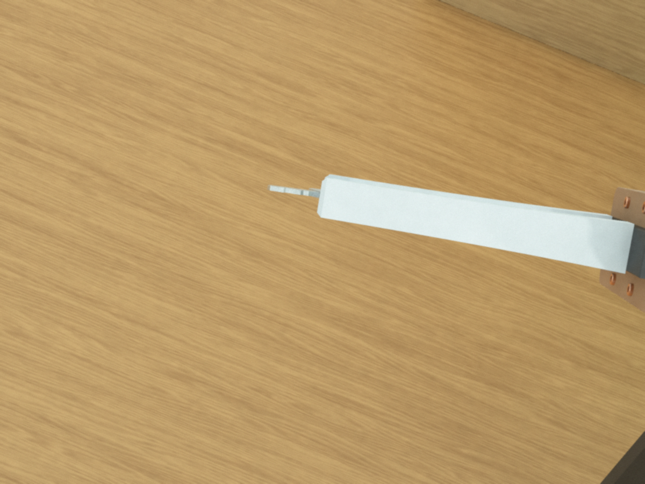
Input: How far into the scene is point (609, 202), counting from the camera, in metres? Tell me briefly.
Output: Approximately 2.243 metres.
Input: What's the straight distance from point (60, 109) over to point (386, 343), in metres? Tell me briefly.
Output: Around 0.647 metres, point to point.
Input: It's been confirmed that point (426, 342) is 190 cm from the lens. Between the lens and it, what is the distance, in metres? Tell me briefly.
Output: Depth: 1.9 metres.
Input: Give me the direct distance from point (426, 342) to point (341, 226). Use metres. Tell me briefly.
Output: I get 0.243 metres.
